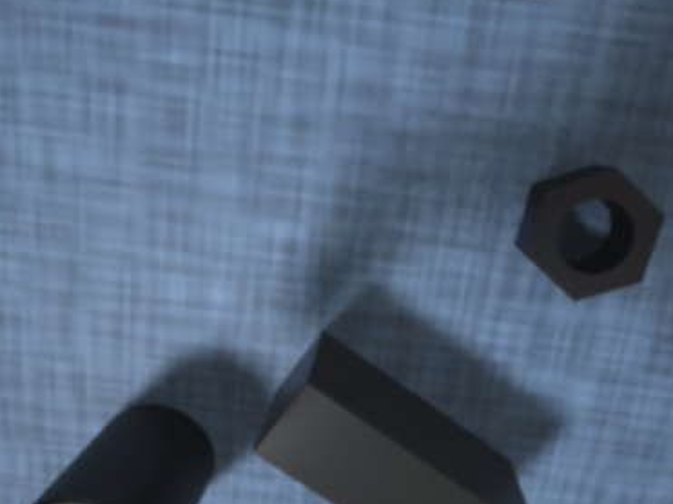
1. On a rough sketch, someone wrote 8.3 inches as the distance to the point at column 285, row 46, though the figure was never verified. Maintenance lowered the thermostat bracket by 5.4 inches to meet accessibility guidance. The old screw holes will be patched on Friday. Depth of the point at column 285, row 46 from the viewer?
6.4 inches
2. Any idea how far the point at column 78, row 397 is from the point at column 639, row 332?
7.2 inches
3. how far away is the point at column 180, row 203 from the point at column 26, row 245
2 inches
